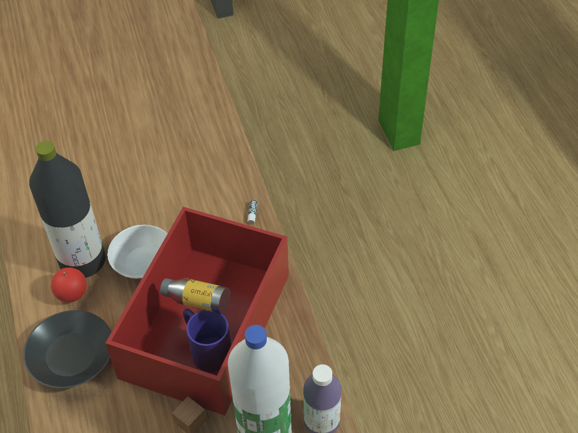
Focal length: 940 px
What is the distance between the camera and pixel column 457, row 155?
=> The z-distance from the camera to pixel column 457, row 155 is 2.92 metres.
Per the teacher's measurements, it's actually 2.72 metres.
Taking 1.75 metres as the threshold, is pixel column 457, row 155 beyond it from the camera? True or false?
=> True.
